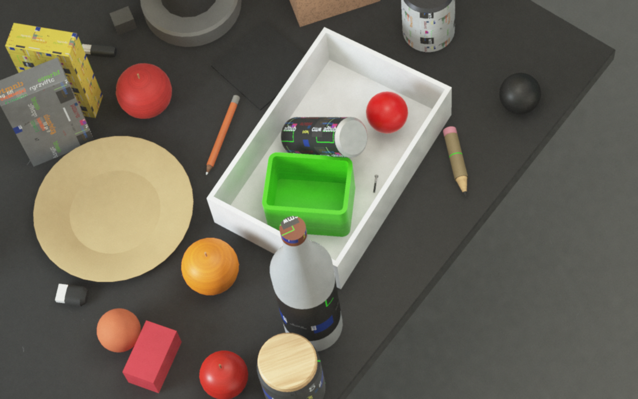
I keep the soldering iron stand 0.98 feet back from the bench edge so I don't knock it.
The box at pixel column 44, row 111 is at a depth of 6.4 feet.
